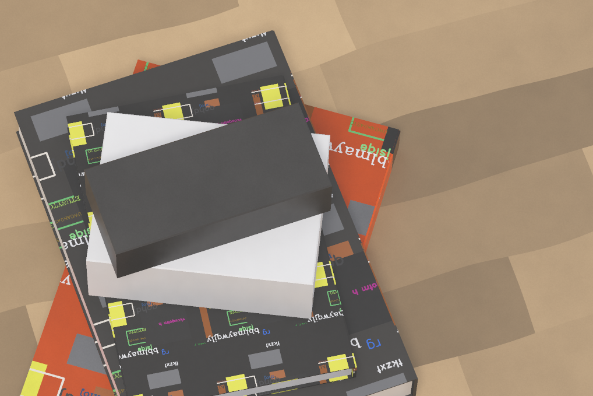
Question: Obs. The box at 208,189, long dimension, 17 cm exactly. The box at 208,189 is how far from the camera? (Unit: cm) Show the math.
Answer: True size = 17.0 cm (given)
Edges: (97, 224), (319, 154)
Size in the image = sqrt((319 - 97)**2 + (224 - 154)**2) = 233 px
Focal length ~ 3650 px
Distance from the camera = focal length * true size / size in the image = 3650 * 17.0 / 233 = 266.3 cm
